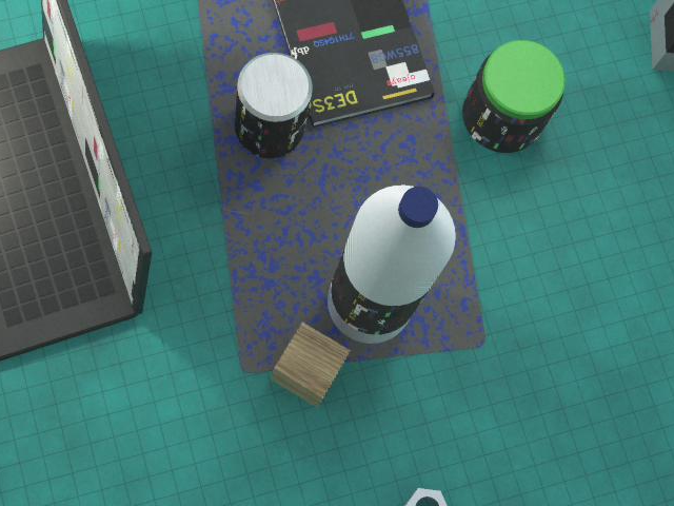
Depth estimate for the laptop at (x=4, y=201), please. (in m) 1.29
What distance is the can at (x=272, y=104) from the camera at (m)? 1.25
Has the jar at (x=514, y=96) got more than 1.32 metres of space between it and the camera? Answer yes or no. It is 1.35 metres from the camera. yes
